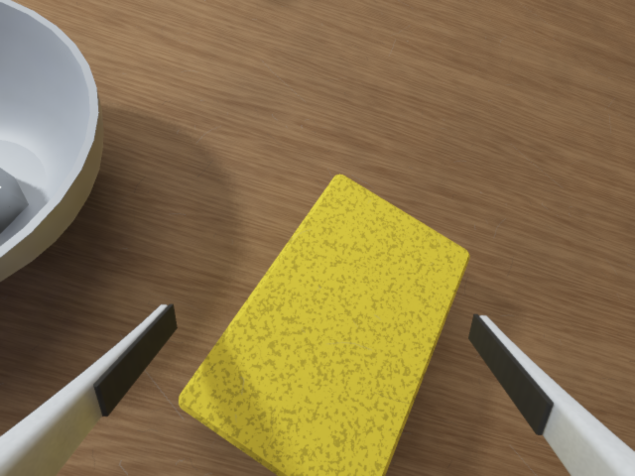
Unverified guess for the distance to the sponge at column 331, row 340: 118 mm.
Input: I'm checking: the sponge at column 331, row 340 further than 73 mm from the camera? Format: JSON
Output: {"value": true}
